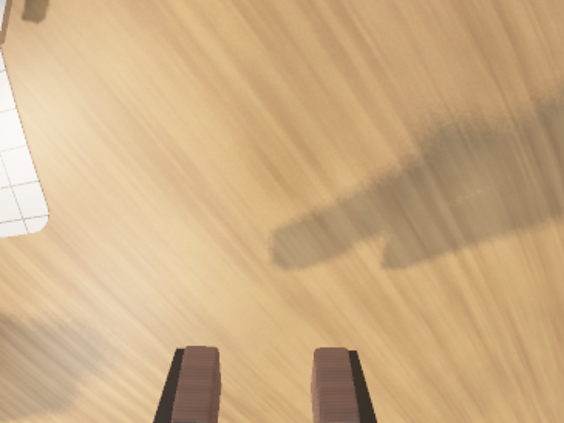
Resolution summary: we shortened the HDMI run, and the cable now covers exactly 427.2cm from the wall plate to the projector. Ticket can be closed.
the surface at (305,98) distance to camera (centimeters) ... 13.9
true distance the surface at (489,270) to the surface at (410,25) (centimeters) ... 9.4
